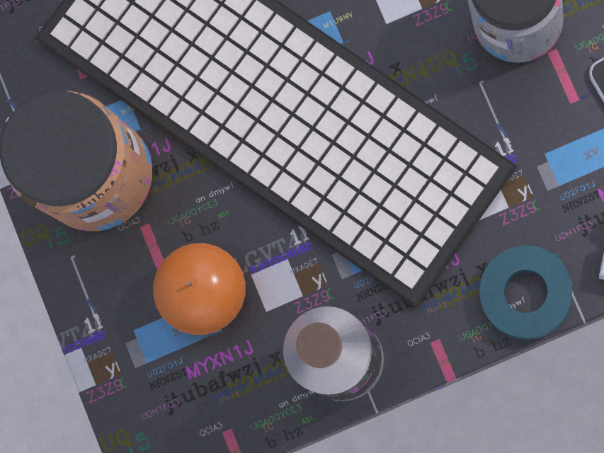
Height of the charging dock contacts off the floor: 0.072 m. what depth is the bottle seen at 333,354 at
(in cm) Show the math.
Real size ≈ 5.9 cm
Edge pixels: (314, 392), (352, 316)
Apparent size = √((352 − 314)² + (392 − 316)²) = 85 px
Focal length ≈ 2010 px
Distance = focal length × real size / apparent size = 2010 × 5.9 / 85 = 139.5 cm
